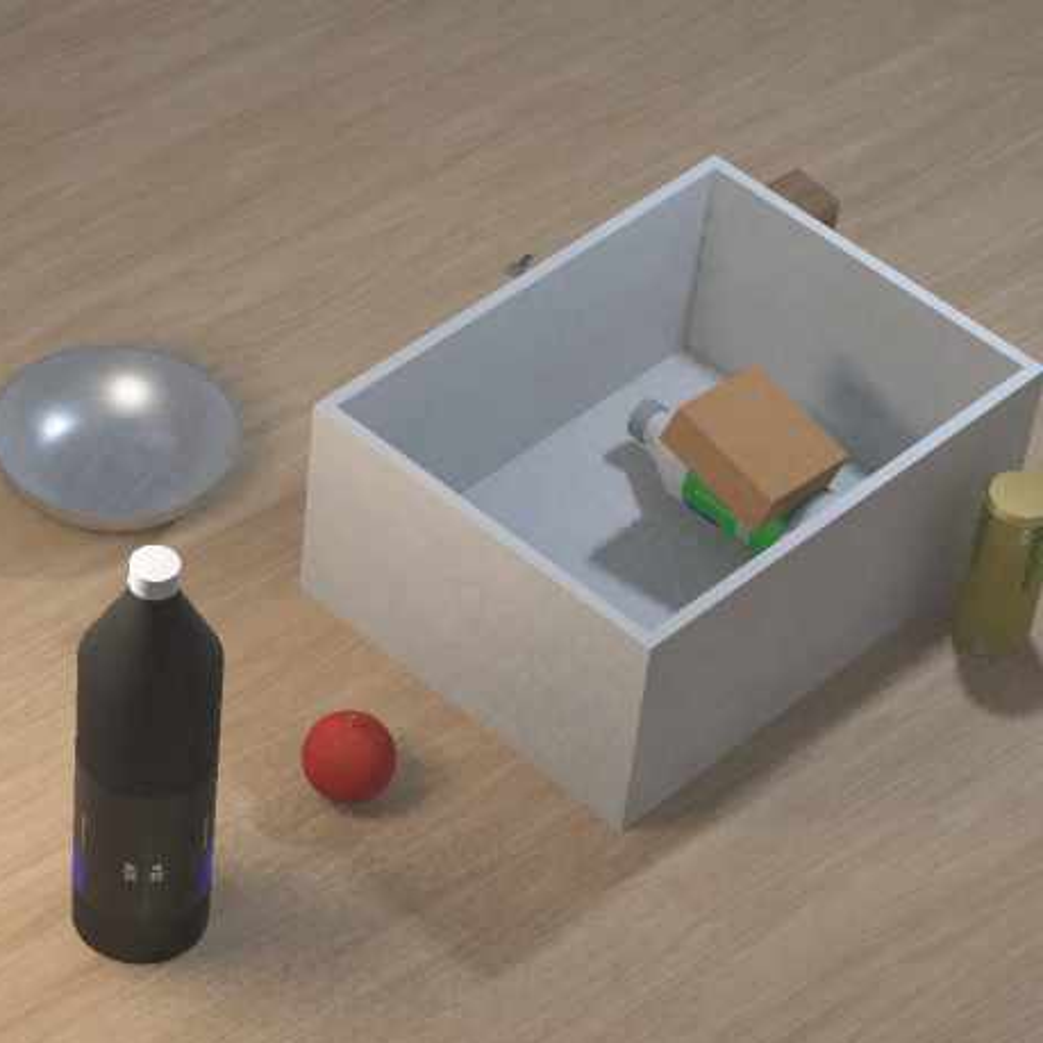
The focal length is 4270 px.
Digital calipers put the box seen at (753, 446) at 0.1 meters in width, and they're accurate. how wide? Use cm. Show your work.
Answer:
Physical size ≈ 10.0 cm, as given
Answer: 10.0 cm
